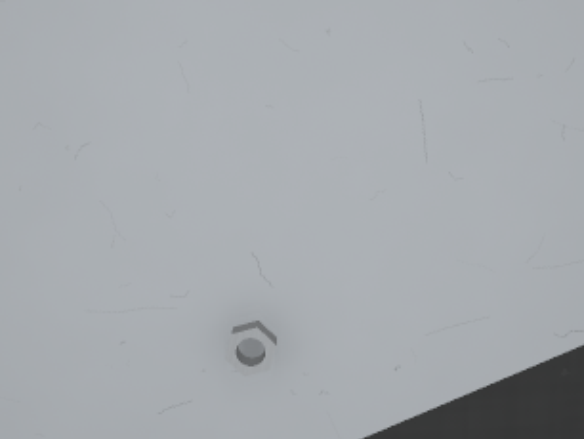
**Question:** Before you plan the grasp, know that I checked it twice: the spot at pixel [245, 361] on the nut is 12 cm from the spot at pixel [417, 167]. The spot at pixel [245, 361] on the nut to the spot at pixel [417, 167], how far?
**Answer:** 12 cm

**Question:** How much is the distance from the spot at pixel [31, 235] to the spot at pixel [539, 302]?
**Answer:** 24 cm

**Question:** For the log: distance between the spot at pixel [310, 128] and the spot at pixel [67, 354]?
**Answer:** 15.6 cm

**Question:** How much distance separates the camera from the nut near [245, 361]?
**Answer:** 27.6 cm

